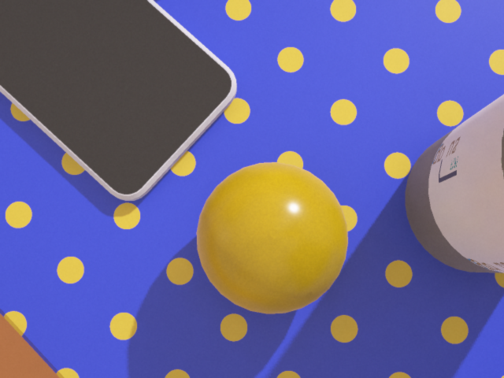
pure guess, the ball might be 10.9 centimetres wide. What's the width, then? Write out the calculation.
Distance: about 25.5 cm
Edges: (197, 238), (347, 238)
Apparent span = 347 - 197 = 150 px
Focal length: about 700 px
True span = distance * apparent span / focal length = 25.5 * 150 / 700 = 5.5 cm
